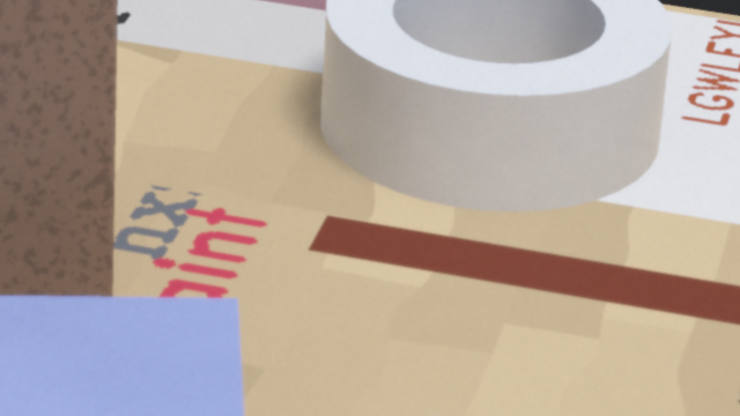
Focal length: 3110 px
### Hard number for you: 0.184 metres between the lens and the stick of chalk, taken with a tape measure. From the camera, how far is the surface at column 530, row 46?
0.482 metres

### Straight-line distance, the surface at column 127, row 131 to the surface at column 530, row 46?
0.065 metres

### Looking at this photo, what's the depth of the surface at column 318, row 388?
0.406 metres

